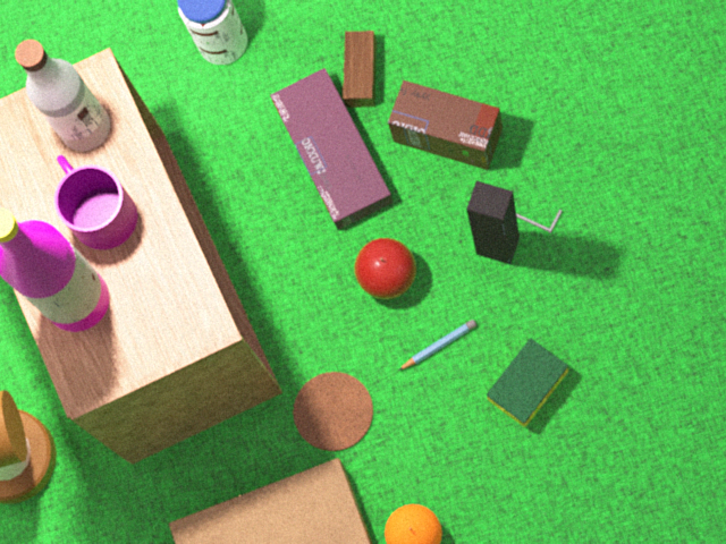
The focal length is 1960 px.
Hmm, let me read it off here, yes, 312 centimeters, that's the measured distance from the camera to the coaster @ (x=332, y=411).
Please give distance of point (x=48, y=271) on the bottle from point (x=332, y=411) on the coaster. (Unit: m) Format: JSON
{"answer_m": 0.69}
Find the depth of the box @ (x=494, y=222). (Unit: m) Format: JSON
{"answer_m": 2.95}
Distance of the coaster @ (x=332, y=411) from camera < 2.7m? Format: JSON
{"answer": false}
